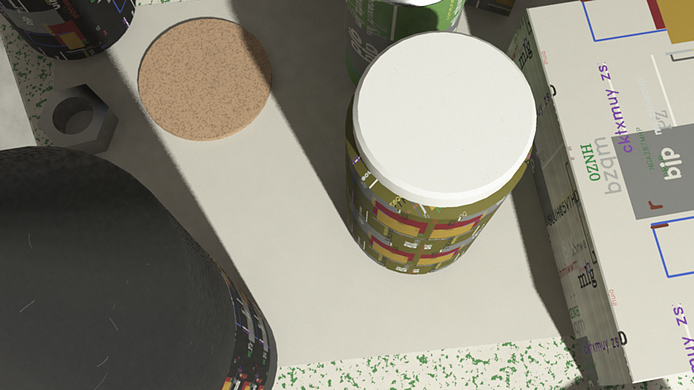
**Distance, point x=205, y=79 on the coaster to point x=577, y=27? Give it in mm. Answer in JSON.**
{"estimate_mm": 229}

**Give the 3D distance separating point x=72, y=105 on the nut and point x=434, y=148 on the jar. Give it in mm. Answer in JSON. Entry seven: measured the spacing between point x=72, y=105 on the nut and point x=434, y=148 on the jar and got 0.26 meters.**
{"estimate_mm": 260}

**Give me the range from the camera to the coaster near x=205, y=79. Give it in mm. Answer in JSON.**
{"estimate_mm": 442}

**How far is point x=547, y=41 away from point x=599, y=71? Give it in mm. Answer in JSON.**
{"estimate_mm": 32}

